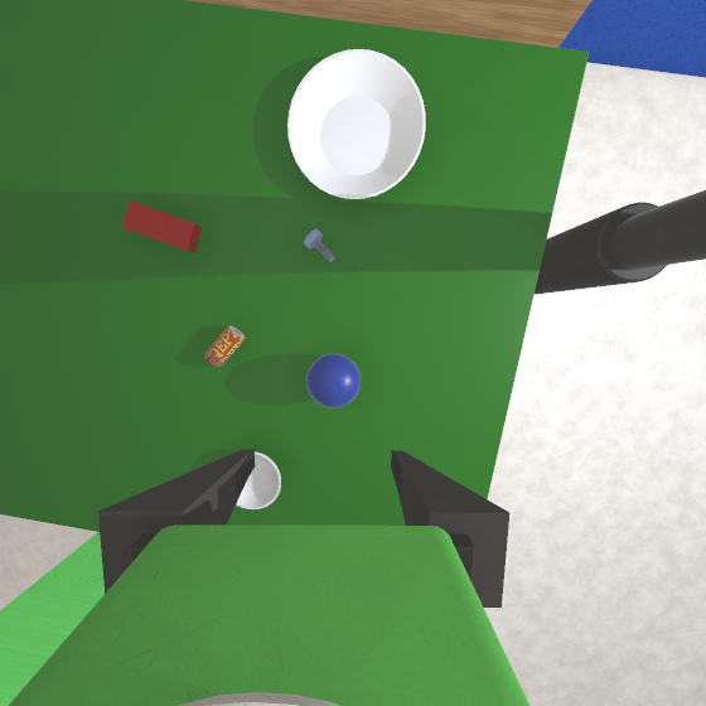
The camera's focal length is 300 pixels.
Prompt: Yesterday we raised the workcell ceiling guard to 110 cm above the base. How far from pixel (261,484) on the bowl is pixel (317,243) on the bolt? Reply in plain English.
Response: As the crow flies, pixel (317,243) on the bolt to pixel (261,484) on the bowl is 33.5 cm.

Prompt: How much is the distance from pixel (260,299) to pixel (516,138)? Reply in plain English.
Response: The segment joining pixel (260,299) and pixel (516,138) has a length of 36.9 cm.

